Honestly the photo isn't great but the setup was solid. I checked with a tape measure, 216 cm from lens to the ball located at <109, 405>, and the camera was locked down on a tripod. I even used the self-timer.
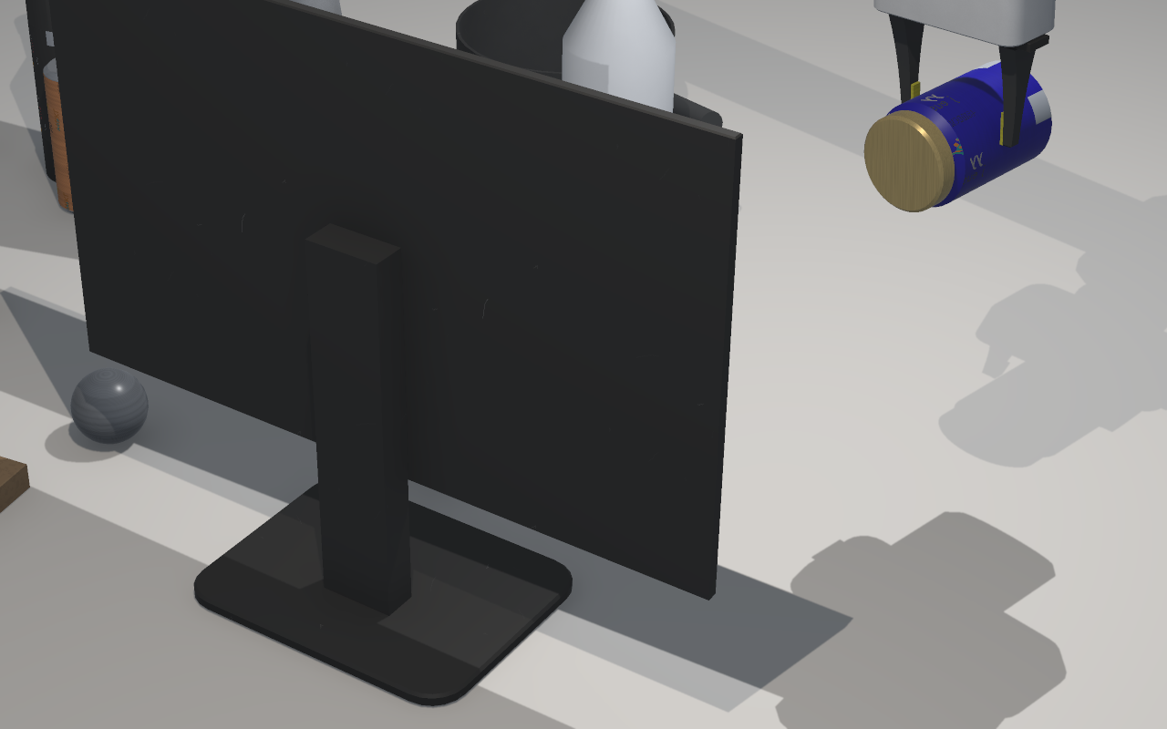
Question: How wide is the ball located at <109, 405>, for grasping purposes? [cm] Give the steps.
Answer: Depth = 216.0 cm (from the question)
Opposite edges: (70, 405), (148, 405)
Size in pixels = 148 - 70 = 78 px
Focal length: about 2290 px
Actual size = depth * size in pixels / focal length = 216.0 * 78 / 2290 = 7.4 cm
